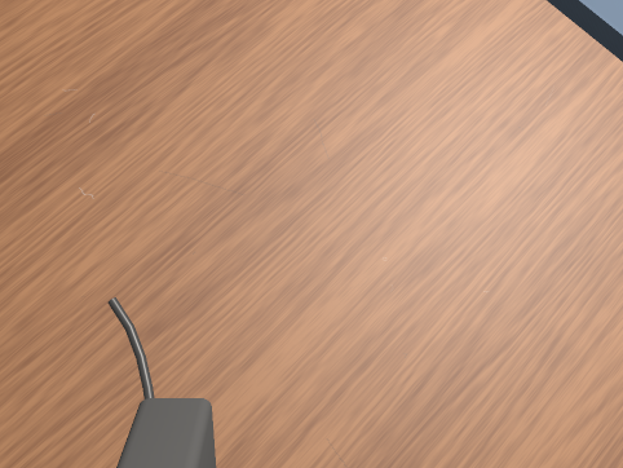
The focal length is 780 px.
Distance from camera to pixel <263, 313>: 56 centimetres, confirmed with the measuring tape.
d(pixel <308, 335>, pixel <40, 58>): 29.4 centimetres
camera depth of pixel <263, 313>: 56 centimetres
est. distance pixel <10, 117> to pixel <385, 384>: 33.7 centimetres
